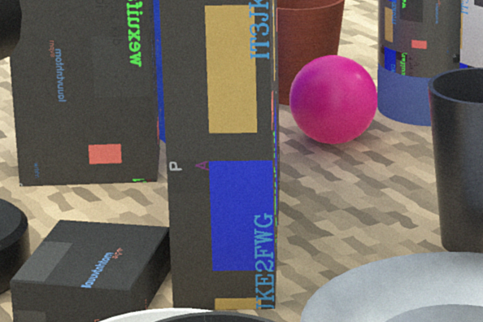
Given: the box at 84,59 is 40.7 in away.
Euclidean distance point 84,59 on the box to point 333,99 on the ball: 7.3 in.
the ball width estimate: 2.5 in.
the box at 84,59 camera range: 40.7 in.
